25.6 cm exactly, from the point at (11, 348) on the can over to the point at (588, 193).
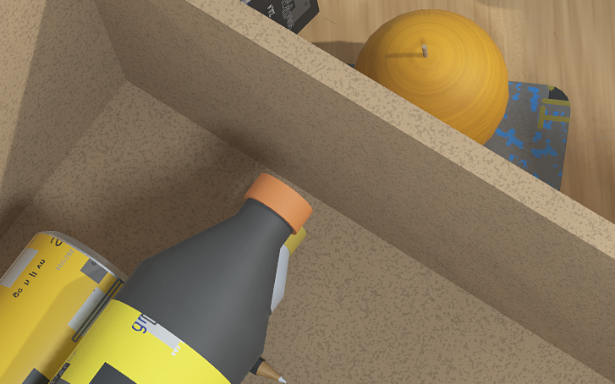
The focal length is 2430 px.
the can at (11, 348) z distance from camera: 91.6 cm
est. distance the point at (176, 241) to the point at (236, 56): 12.2 cm
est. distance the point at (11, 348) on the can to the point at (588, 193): 25.6 cm
